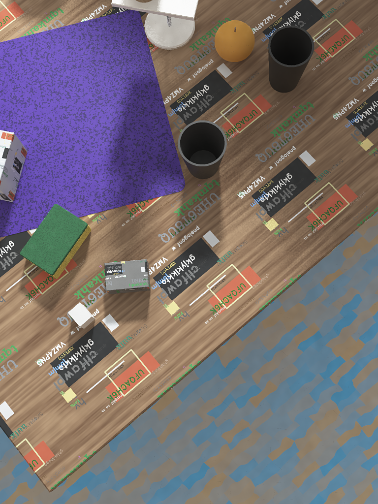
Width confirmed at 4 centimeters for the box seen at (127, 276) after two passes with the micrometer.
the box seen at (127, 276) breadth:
4 centimeters
